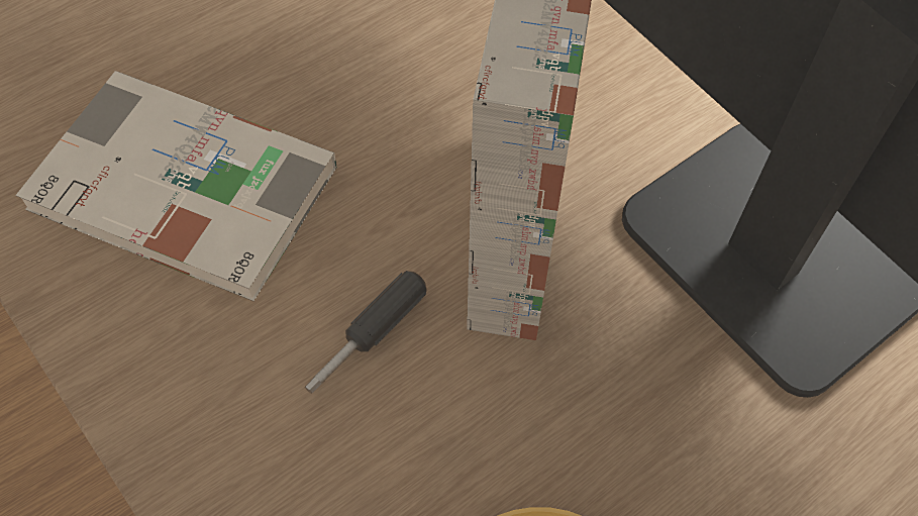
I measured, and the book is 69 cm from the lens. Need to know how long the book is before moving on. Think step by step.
Depth: about 69.0 cm (your figure)
Endpoints: (64, 135), (298, 229)
Apparent span = sqrt((298 - 64)^2 + (229 - 135)^2) = 252 px
Focal length: about 980 px
Real span = depth * apparent span / focal length = 69.0 * 252 / 980 = 17.7 cm
